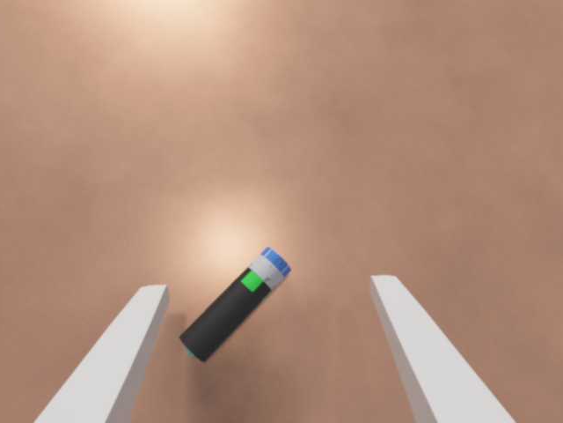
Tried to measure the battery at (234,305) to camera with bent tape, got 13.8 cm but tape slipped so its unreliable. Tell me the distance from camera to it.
roughly 15.3 cm
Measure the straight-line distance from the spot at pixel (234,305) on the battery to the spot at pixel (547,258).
roughly 15.4 cm
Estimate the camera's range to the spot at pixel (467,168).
roughly 19.6 cm
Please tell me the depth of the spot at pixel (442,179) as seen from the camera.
roughly 19.3 cm
